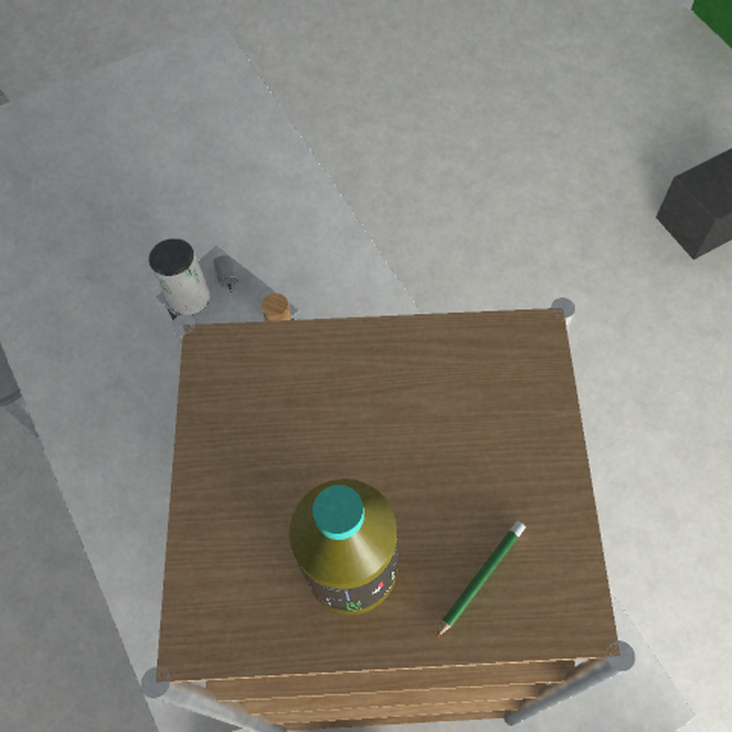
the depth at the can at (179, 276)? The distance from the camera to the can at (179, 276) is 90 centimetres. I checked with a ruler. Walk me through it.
Distance = 90.0 cm, as given
Answer: 90.0 cm
